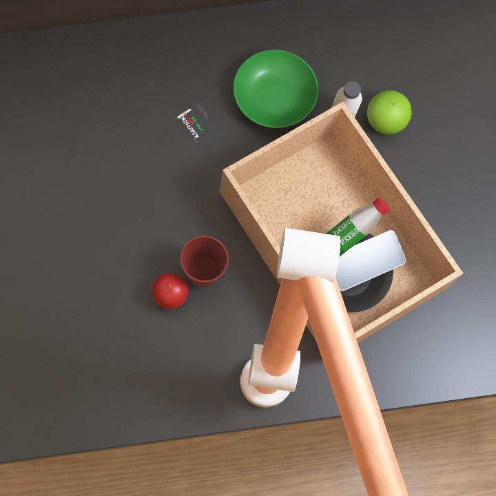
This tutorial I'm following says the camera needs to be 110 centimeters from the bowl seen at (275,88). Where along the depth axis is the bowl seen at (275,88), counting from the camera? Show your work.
Real size ≈ 16.3 cm
Opposite edges: (233, 88), (317, 88)
Size in the image = 317 - 233 = 84 px
Focal length ≈ 1050 px
Depth = focal length × real size / size in the image = 1050 × 16.3 / 84 = 203.8 cm
